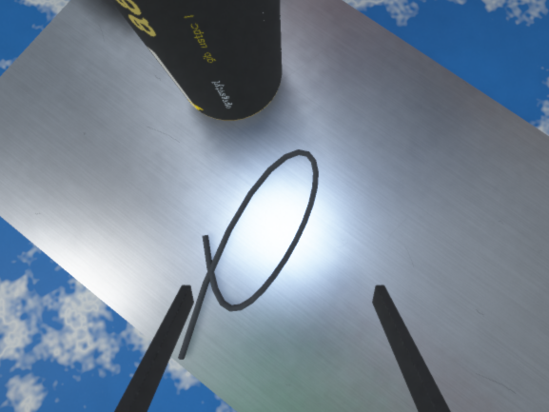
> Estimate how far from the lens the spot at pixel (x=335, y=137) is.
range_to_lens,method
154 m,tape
154 m can't be right. It looks like about 154 mm.
